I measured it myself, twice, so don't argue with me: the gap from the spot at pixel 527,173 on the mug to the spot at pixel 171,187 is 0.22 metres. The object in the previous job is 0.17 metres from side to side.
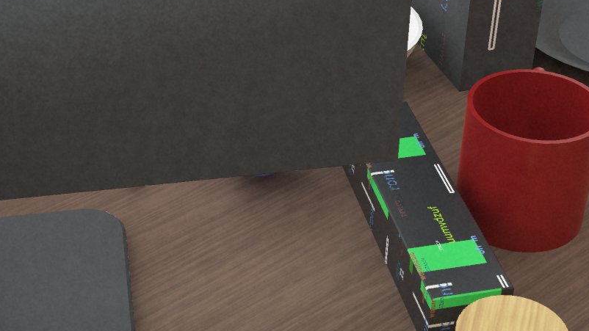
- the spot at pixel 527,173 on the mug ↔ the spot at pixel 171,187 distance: 0.22 metres
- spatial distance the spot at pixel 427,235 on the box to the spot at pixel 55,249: 0.21 metres
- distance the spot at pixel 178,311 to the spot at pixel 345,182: 0.152 metres
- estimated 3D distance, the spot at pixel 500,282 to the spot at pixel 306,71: 0.149 metres
